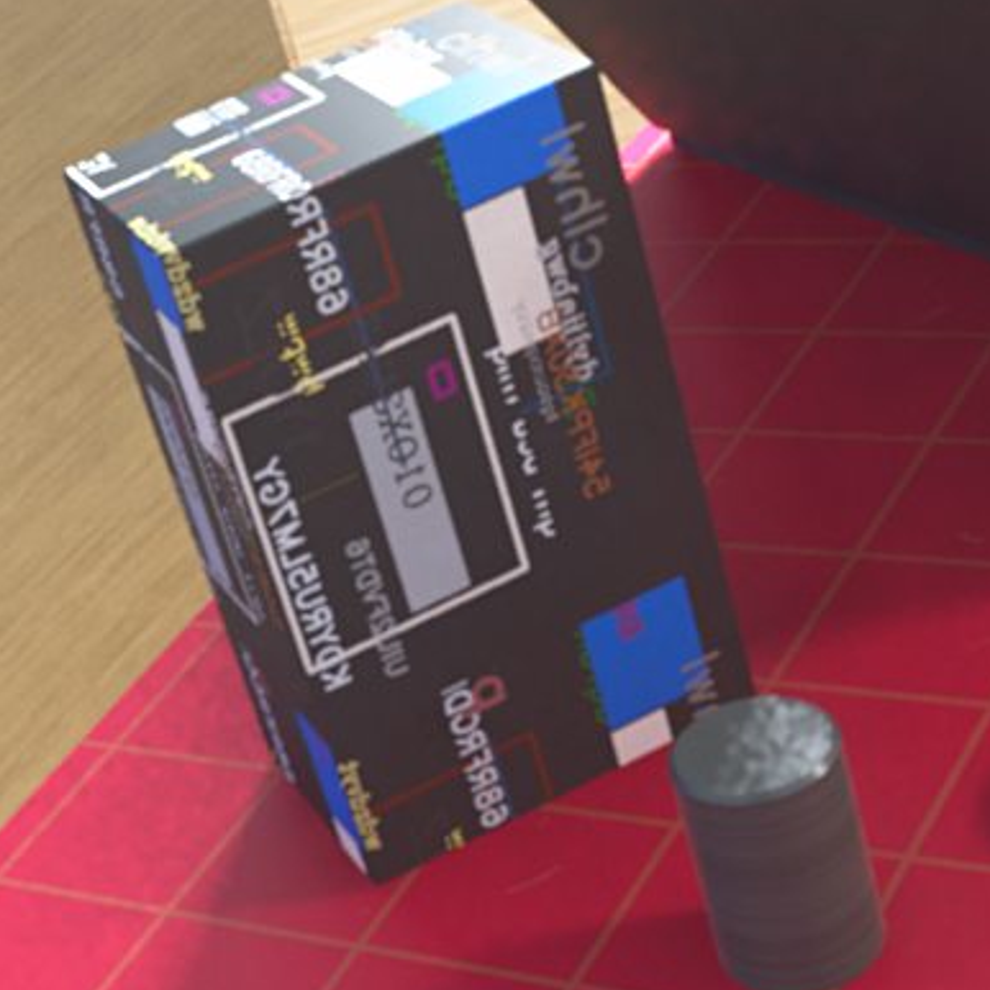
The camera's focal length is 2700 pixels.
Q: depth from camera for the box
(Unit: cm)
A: 57.8 centimeters
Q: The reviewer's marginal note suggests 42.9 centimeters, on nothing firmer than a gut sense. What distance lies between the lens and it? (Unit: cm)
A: 57.8 centimeters
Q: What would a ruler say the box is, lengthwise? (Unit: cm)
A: 17.7 centimeters
